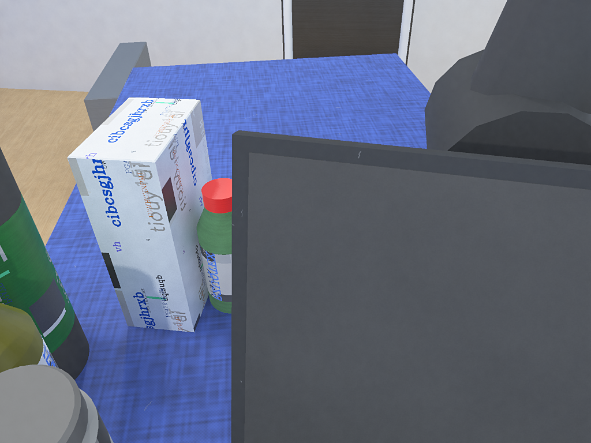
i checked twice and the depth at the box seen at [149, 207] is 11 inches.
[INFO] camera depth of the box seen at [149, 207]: 11 inches
